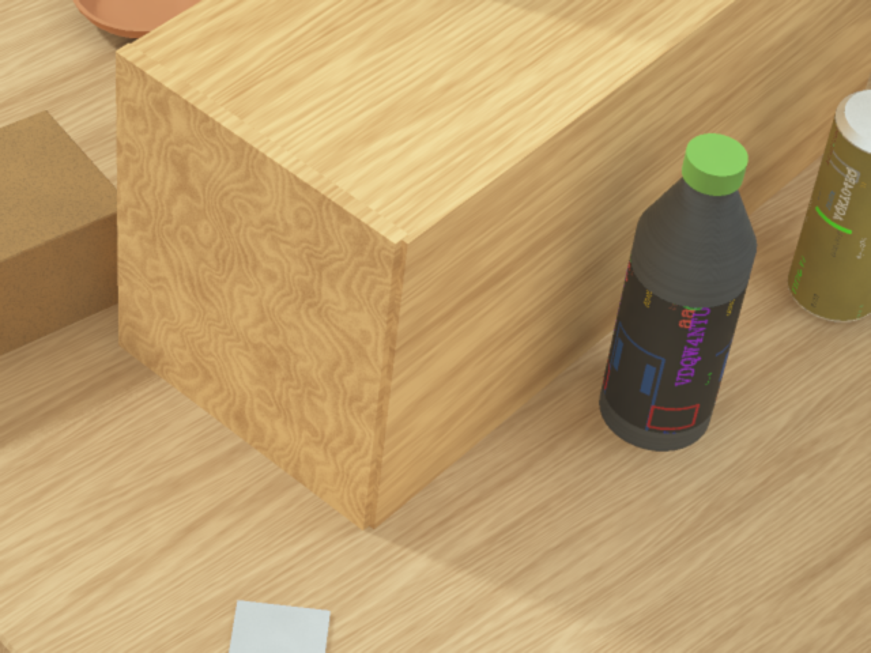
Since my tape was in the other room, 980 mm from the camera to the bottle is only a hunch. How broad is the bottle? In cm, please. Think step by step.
Depth: about 116.4 cm
Opposite edges: (627, 277), (741, 307)
Apparent size = sqrt((741 - 627)^2 + (307 - 277)^2) = 118 px
Focal length: about 2320 px
Actual size = depth * apparent size / focal length = 116.4 * 118 / 2320 = 5.9 cm
